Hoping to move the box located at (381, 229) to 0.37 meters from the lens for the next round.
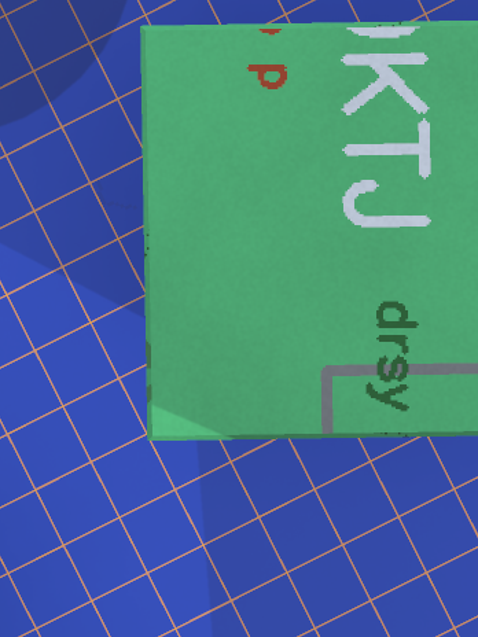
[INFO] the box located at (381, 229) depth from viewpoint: 0.46 meters
